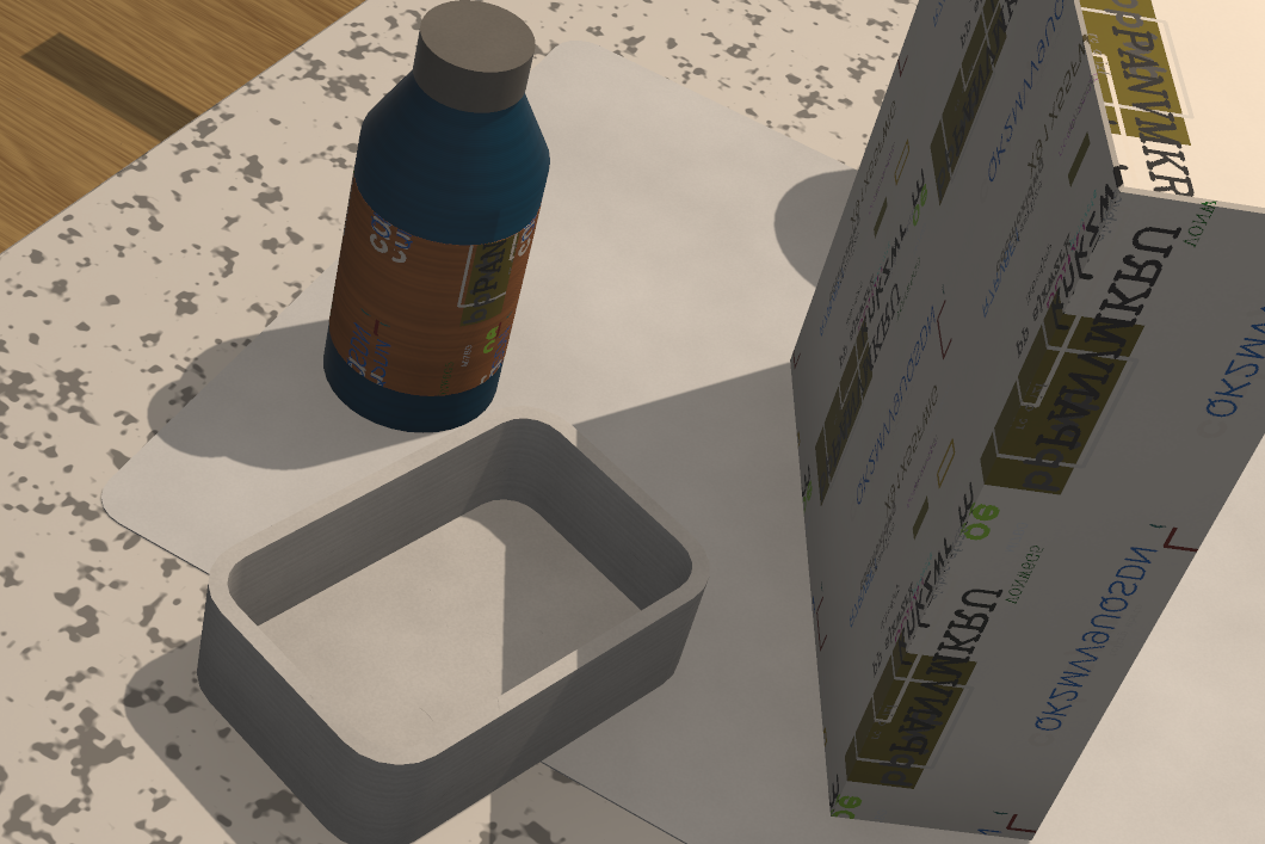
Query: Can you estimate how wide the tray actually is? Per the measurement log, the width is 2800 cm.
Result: About 9 cm, going by the photo. Is 2800 cm a typo?
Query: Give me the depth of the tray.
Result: around 64 cm
